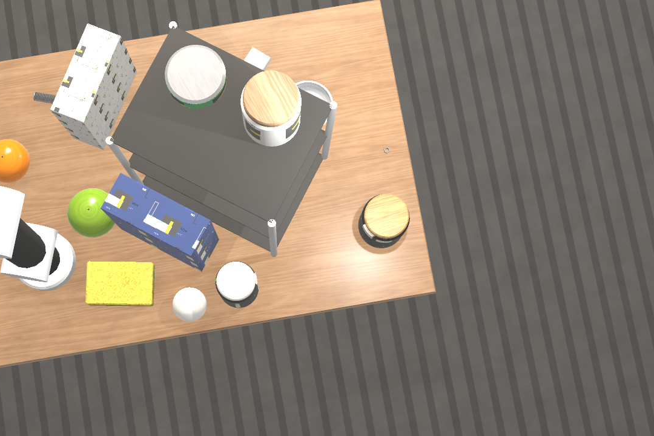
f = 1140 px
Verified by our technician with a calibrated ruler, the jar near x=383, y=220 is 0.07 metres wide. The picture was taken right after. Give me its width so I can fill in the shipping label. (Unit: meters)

0.07 metres

